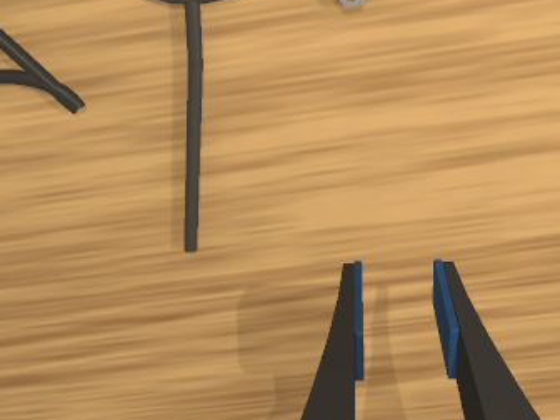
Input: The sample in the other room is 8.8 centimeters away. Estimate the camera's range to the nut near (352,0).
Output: That's 24.4 centimeters.
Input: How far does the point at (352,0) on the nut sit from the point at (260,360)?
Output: Roughly 20.4 centimeters.
